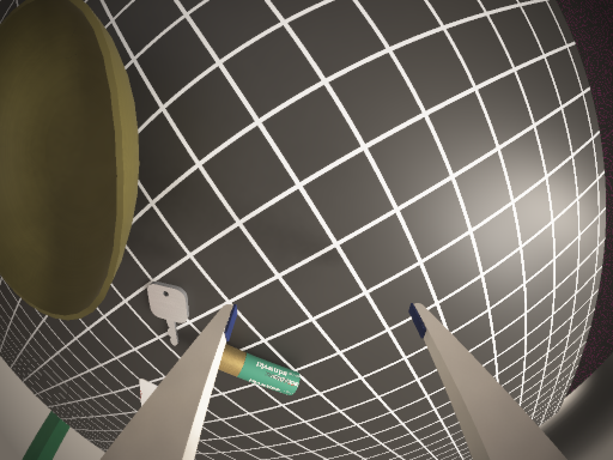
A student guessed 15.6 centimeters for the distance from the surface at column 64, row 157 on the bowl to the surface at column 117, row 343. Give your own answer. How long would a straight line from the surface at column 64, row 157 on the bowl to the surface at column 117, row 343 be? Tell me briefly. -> About 14.9 centimeters apart.
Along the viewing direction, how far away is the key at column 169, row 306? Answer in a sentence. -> It's roughly 14.8 centimeters from the lens.
